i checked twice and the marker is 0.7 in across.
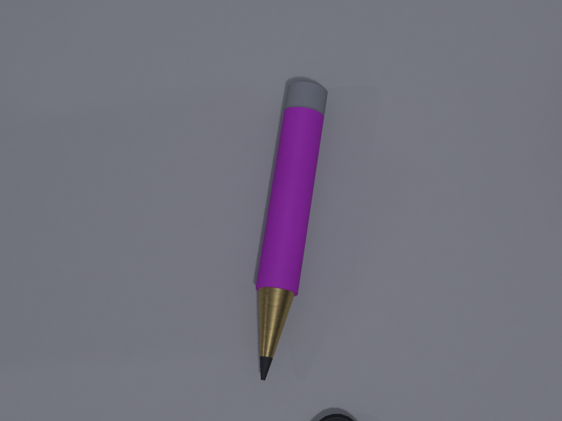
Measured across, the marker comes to 0.7 in.
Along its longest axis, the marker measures 5.2 in.
